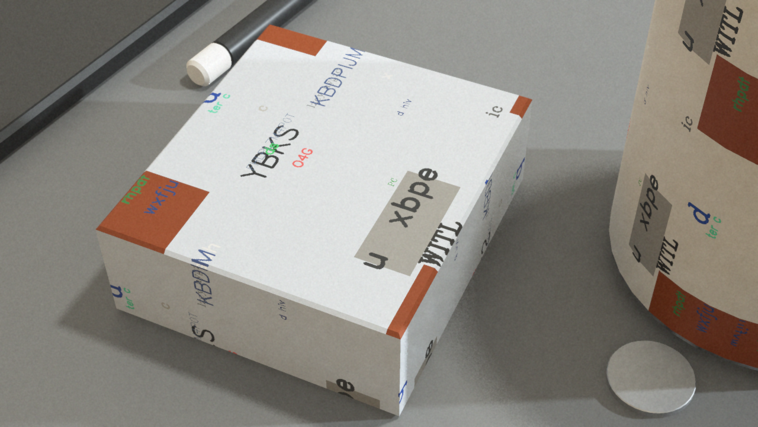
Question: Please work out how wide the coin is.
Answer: Around 19 mm.

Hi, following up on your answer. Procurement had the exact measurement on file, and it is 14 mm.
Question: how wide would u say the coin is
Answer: 14 mm.

